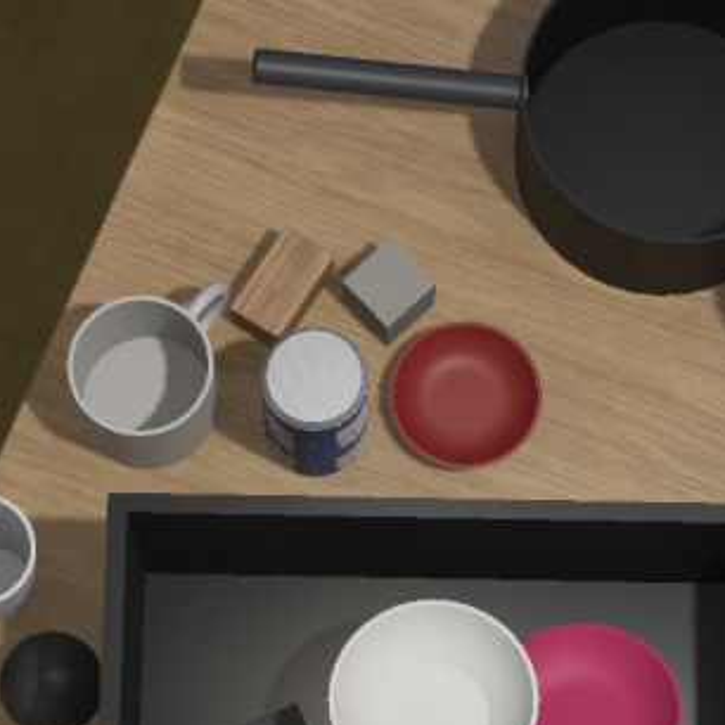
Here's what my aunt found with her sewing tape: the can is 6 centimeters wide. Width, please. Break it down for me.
Real span ≈ 6.0 cm (from the question)
Answer: 6.0 cm
